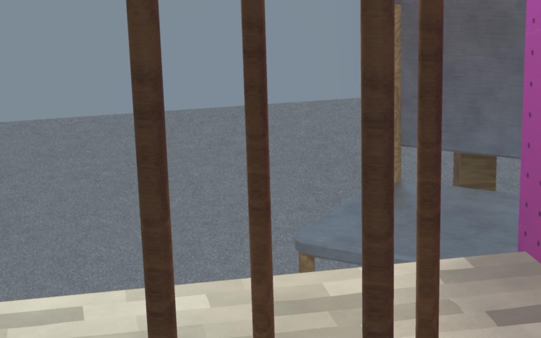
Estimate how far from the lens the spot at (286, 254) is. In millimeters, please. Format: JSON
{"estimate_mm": 3078}

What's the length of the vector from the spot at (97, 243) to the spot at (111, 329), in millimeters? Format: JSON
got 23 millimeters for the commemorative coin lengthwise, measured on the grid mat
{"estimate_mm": 2678}

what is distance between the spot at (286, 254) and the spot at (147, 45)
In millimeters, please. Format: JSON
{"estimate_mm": 2789}

